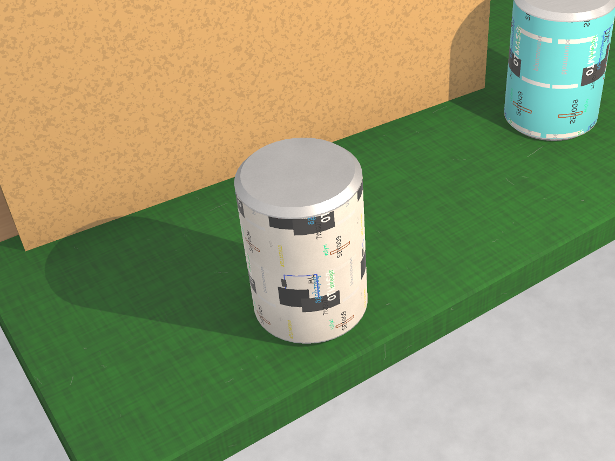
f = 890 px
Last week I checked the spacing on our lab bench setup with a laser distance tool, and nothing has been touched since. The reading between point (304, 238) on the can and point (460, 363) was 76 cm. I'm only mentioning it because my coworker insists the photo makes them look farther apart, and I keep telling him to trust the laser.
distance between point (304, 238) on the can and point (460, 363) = 76 cm.
